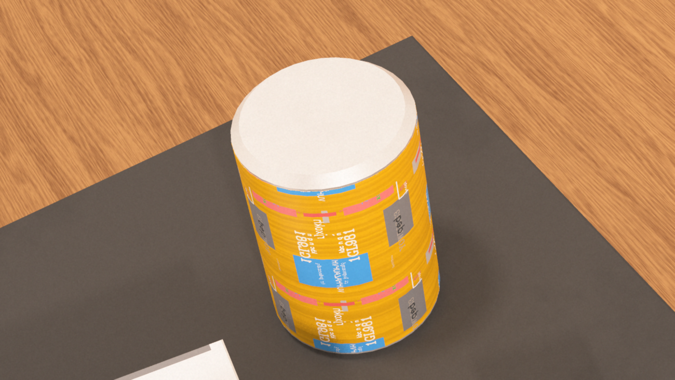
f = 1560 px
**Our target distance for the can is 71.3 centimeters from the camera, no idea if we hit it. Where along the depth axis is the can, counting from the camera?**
59.5 centimeters.

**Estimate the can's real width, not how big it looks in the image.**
7.2 centimeters.

